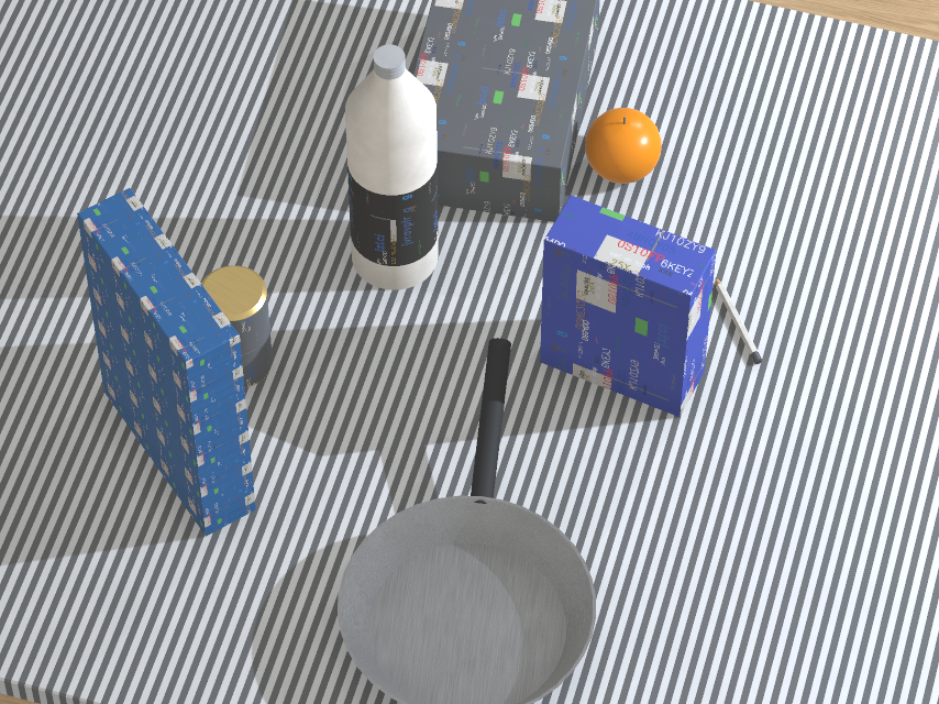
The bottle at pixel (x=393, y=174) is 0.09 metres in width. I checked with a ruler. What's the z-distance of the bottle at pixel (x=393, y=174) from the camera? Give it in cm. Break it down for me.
Real size = 9.0 cm (from the question)
Edge pixels: (347, 168), (436, 166)
Size in the image = sqrt((436 - 347)^2 + (168 - 166)^2) = 89 px
Focal length: about 3370 px
Depth = focal length * real size / size in the image = 3370 * 9.0 / 89 = 340.8 cm
